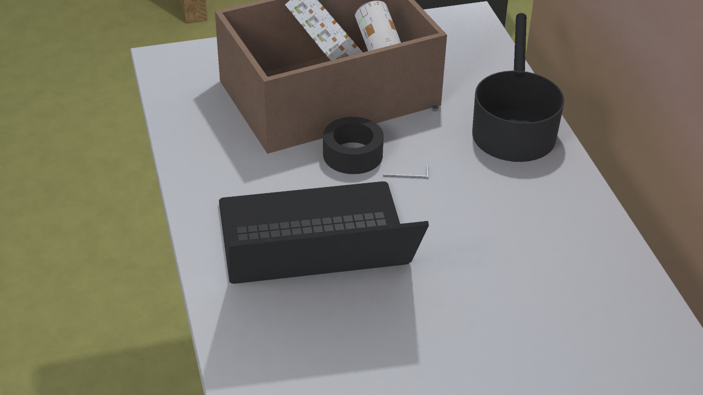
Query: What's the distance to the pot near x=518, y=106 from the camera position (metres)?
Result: 2.3
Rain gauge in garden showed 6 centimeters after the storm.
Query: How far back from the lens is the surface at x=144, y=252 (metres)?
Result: 3.12
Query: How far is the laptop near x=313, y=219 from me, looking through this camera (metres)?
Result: 2.04
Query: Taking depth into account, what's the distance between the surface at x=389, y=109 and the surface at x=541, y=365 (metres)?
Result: 0.67
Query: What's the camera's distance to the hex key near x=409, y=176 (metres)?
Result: 2.15
